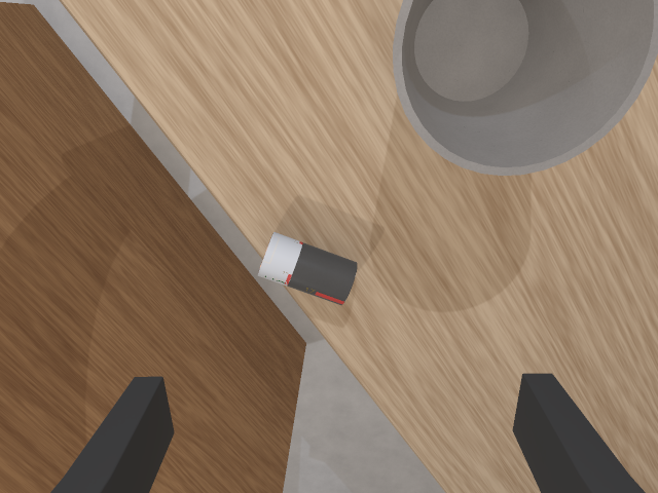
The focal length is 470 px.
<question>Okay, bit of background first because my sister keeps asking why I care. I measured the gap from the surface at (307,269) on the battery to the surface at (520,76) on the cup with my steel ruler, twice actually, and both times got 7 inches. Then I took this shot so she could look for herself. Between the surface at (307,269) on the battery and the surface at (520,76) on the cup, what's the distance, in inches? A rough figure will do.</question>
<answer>7</answer>
